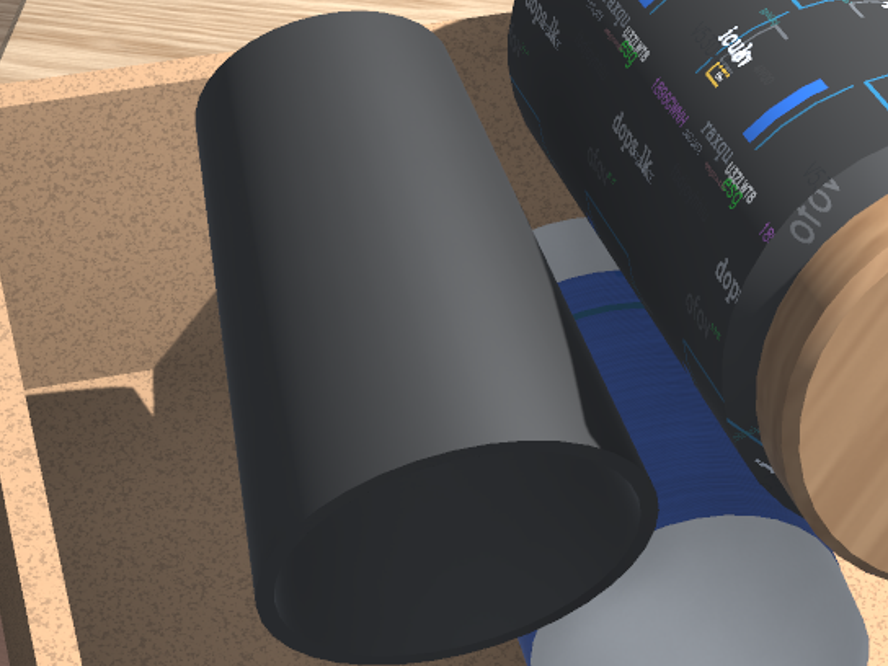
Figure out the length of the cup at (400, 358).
Around 4.2 in

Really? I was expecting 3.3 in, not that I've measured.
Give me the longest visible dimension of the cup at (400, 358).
Around 4.2 in

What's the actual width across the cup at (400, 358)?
Around 2.2 in

